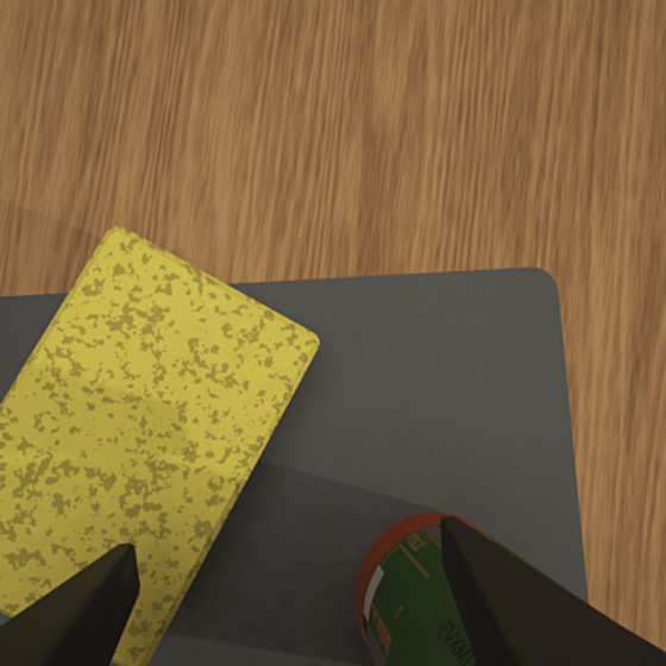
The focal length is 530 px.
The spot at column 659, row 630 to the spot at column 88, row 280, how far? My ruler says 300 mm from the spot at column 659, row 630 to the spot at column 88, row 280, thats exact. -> 300 mm
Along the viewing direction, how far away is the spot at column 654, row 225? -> 269 mm
